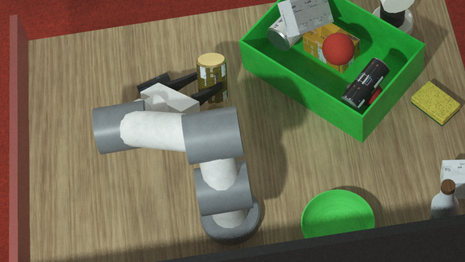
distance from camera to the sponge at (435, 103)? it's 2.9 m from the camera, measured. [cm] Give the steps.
Depth = 290.0 cm, as given
There's nothing to calculate: the depth is 290.0 cm.
